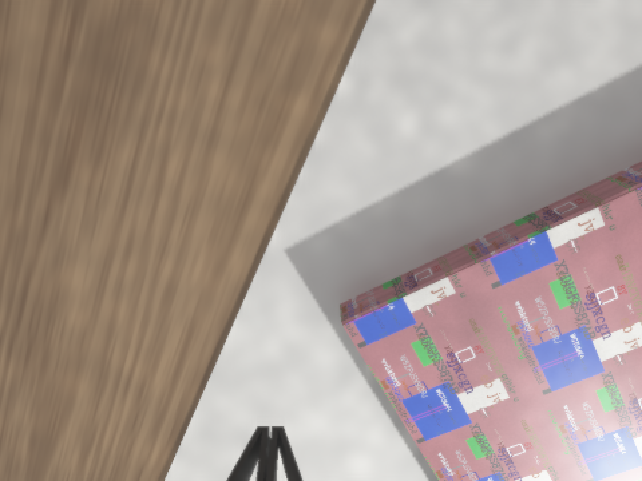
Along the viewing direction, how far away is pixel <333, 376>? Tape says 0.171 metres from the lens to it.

0.171 metres

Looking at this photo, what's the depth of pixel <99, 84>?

around 0.134 metres

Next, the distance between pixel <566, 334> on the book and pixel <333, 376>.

around 0.074 metres

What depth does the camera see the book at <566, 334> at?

around 0.152 metres

